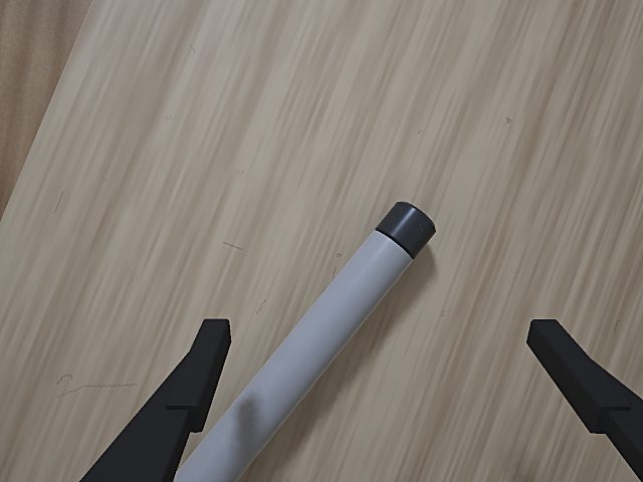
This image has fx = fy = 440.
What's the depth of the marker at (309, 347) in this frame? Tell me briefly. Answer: Looks like 12.5 cm.
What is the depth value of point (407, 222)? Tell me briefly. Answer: Looks like 12.9 cm.
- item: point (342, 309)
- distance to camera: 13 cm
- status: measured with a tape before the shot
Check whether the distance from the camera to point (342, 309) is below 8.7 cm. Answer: No.
